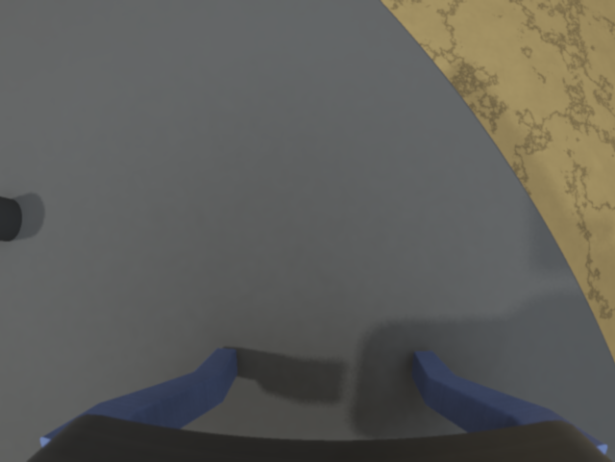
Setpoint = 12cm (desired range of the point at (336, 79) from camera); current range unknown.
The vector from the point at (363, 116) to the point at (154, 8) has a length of 11.8cm.
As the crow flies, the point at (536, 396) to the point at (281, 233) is 13.2cm.
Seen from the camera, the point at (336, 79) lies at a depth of 15.2cm.
